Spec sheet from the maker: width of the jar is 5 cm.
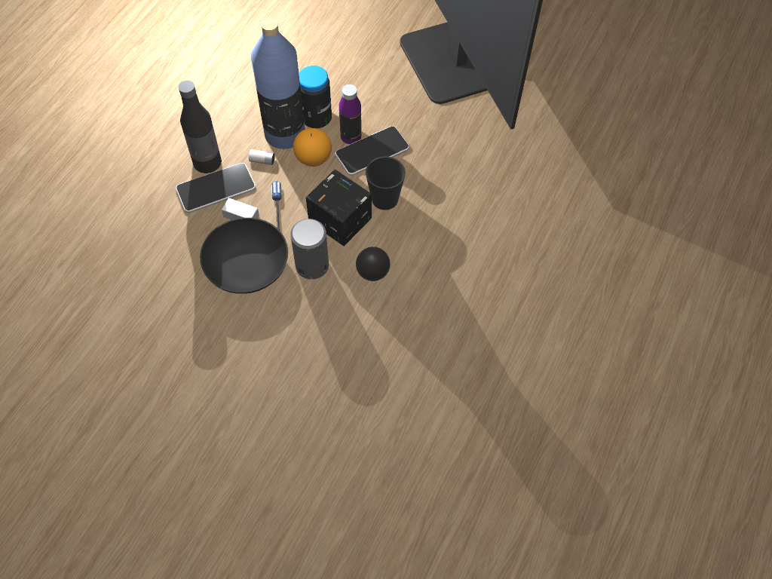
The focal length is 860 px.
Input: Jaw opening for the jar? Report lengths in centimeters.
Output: 5 cm
